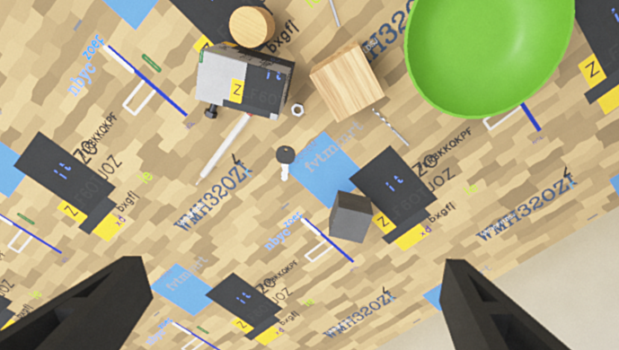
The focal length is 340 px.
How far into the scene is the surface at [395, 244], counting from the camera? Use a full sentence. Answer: Seen from the camera, the surface at [395, 244] lies at a depth of 46.7 centimetres.
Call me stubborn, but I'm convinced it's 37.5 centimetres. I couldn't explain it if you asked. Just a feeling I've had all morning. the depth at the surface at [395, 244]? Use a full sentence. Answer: In camera coordinates, the surface at [395, 244] has a depth of 46.7 centimetres.
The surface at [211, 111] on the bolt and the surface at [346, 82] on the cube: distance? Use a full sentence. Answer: From the surface at [211, 111] on the bolt to the surface at [346, 82] on the cube it is 15.9 centimetres.
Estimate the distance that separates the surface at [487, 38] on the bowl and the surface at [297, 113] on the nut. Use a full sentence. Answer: The straight-line distance between the surface at [487, 38] on the bowl and the surface at [297, 113] on the nut is 21.4 centimetres.
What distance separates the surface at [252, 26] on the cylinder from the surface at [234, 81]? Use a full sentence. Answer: From the surface at [252, 26] on the cylinder to the surface at [234, 81] it is 5.4 centimetres.
